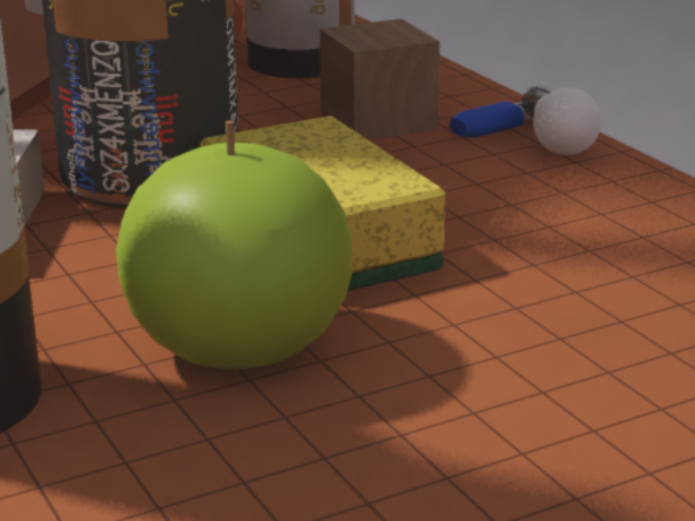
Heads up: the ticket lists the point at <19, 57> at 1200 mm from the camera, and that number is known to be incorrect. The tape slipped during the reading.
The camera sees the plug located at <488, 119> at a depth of 623 mm.
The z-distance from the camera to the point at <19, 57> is 708 mm.
